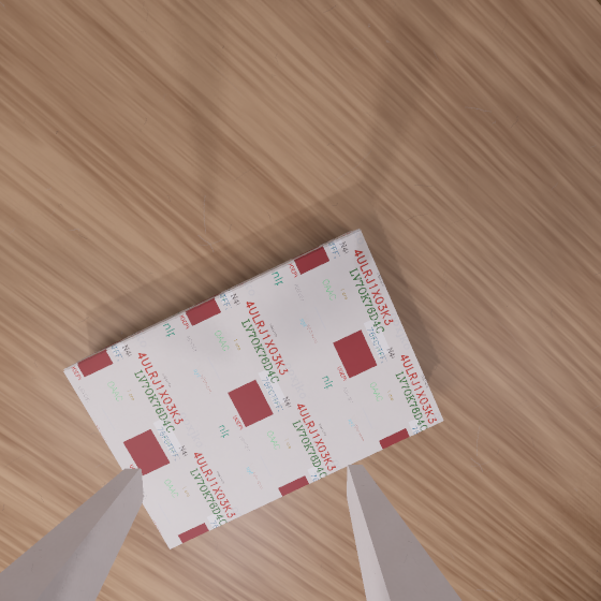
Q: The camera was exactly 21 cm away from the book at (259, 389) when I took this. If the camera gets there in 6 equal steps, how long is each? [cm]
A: Going by the figure you gave, it's 3.5 cm.
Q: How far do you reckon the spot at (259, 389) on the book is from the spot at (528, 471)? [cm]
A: 20.1 cm
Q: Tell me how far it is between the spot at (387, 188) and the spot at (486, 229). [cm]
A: I get 6.8 cm.
